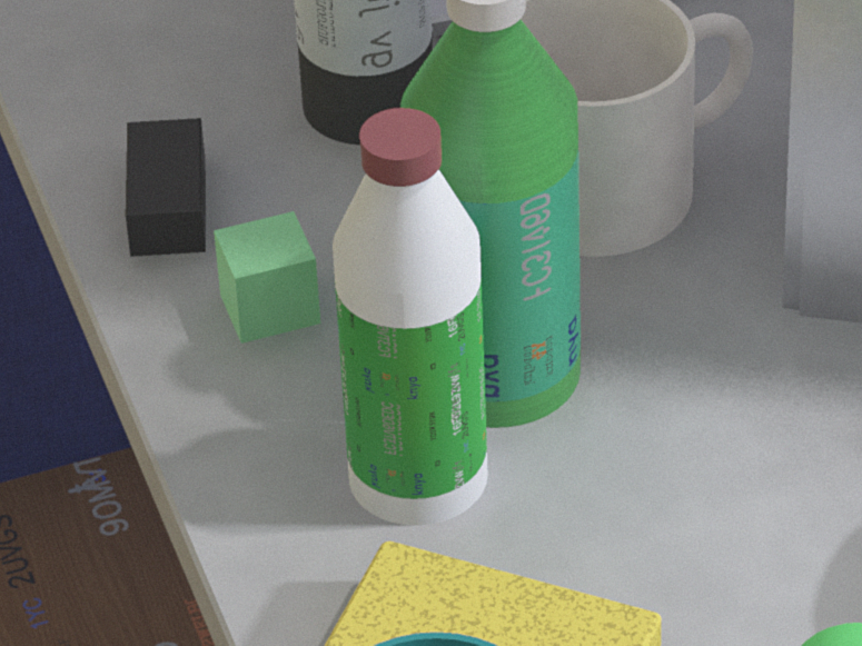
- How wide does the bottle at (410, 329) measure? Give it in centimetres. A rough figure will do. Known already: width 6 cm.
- 6 cm
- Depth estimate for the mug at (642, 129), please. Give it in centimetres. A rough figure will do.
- approximately 163 cm
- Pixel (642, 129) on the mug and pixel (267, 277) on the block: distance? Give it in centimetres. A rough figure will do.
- approximately 18 cm
